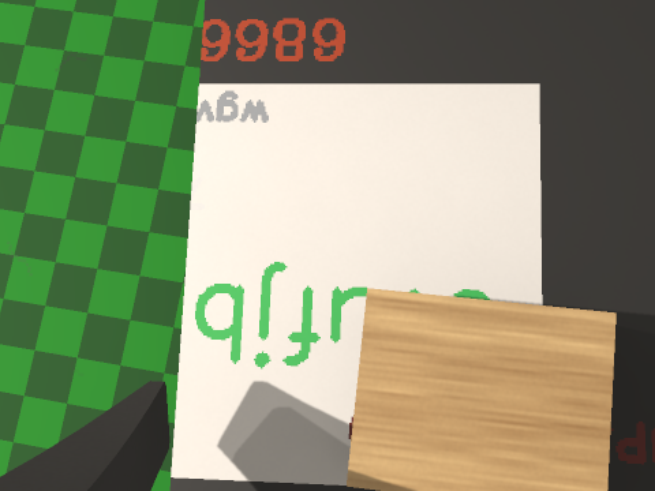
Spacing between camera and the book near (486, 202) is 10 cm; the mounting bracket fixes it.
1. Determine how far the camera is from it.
10 cm.
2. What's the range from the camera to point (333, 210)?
10.2 cm.
